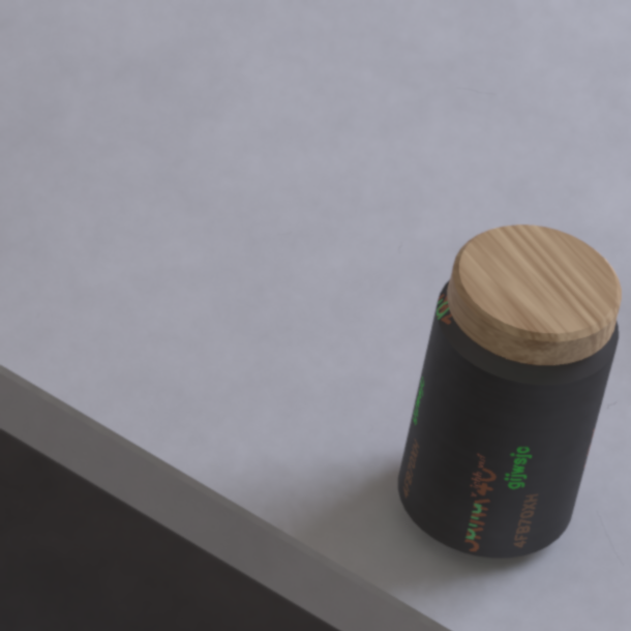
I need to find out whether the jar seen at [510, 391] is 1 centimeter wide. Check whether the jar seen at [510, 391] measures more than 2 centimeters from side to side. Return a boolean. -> True
